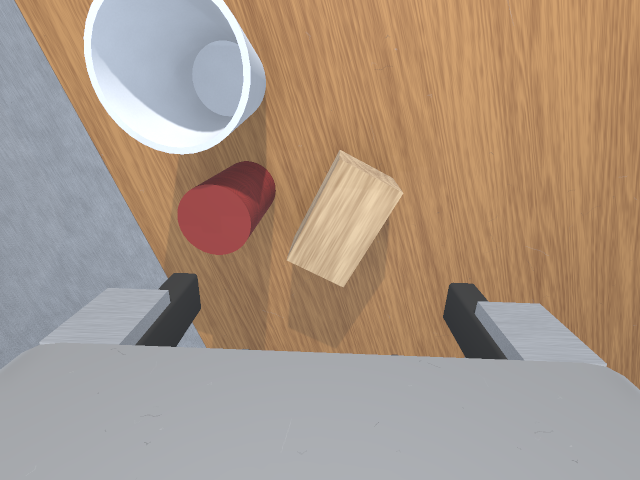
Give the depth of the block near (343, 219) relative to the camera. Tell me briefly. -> The depth is 0.197 metres.
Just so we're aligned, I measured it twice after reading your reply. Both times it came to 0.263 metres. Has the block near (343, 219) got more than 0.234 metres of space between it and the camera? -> Yes.
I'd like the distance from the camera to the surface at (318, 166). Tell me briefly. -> That's 0.301 metres.
